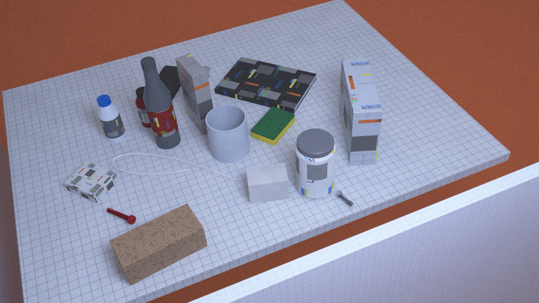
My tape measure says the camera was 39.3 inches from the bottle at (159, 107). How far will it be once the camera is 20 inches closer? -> 19.3 inches.
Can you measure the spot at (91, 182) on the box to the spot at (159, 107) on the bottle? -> 7.4 inches.
